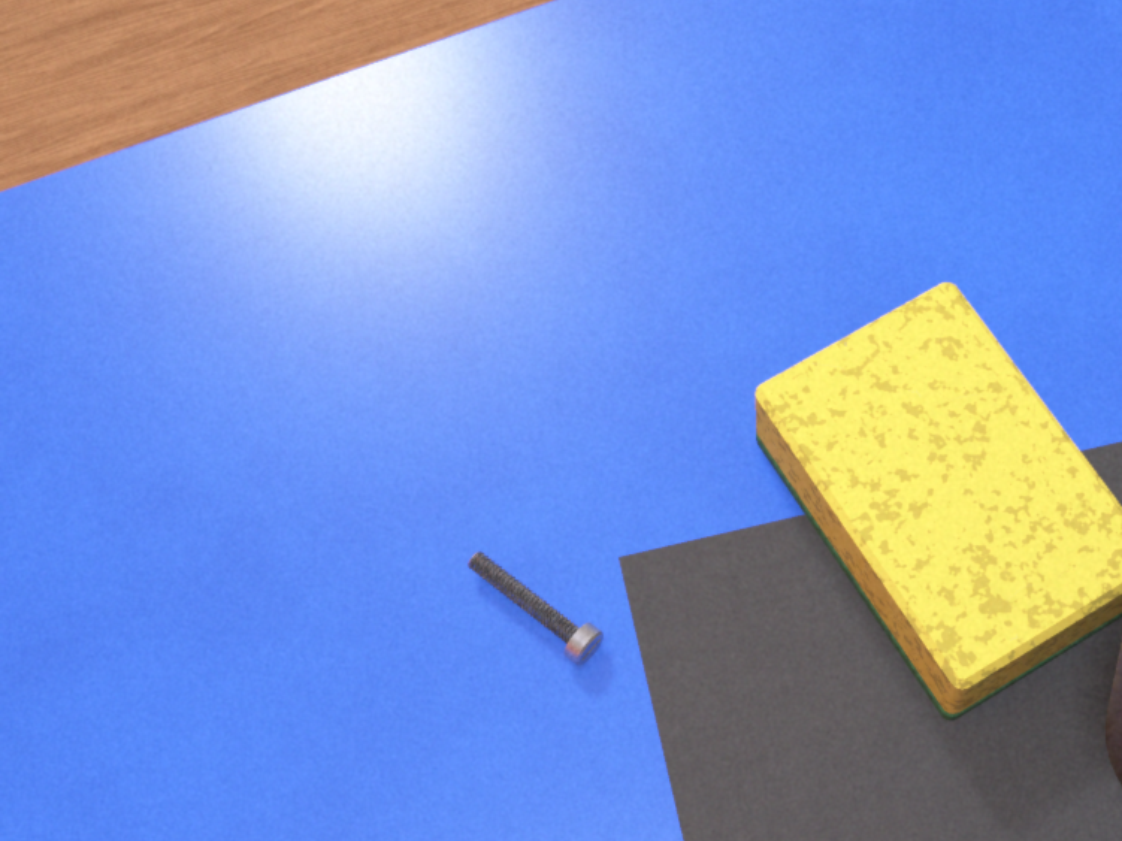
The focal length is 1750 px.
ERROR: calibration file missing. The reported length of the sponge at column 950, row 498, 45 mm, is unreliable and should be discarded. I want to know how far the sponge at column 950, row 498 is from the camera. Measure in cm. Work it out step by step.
Physical size ≈ 10.3 cm
Endpoints: (847, 336), (1061, 653)
Size in pixels = √((1061 − 847)² + (653 − 336)²) = 382 px
Depth = focal length × physical size ÷ size in pixels = 1750 × 10.3 ÷ 382 = 47.2 cm
